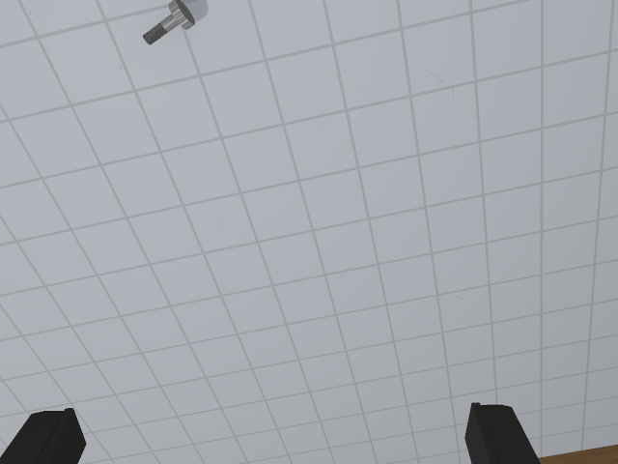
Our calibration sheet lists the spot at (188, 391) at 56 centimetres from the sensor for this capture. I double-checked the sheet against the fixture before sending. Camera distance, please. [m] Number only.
0.56
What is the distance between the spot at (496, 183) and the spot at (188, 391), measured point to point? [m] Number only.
0.373
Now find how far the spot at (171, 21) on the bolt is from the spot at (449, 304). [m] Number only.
0.342
